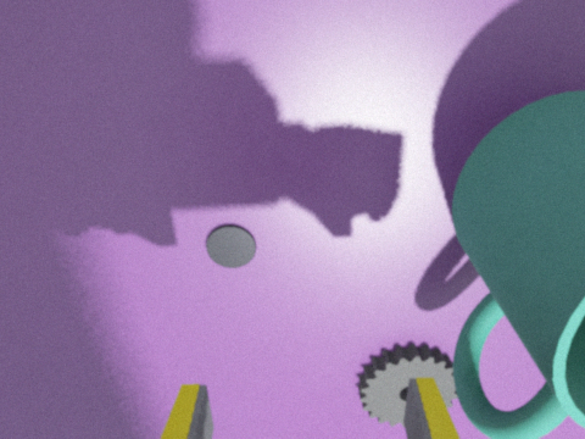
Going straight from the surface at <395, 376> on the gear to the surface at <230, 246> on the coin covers 9.9 centimeters.
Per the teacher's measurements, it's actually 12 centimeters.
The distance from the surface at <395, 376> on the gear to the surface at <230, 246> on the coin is 12 centimeters.
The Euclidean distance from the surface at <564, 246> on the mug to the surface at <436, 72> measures 8.8 centimeters.
